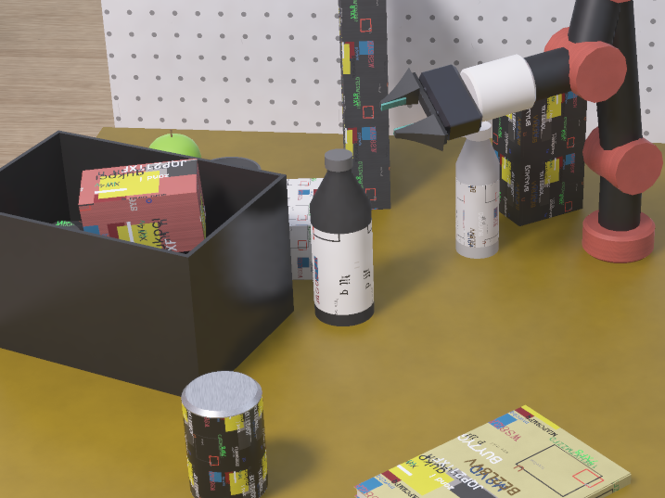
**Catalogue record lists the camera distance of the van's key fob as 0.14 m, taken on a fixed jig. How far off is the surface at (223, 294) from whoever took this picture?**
The range from the camera to the surface at (223, 294) is 1.65 m.

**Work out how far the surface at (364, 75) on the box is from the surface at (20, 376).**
Straight-line distance, the surface at (364, 75) on the box to the surface at (20, 376): 0.55 m.

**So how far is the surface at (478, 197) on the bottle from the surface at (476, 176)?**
The straight-line distance between the surface at (478, 197) on the bottle and the surface at (476, 176) is 0.03 m.

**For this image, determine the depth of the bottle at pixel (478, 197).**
Relative to the camera, the bottle at pixel (478, 197) sits at a depth of 1.86 m.

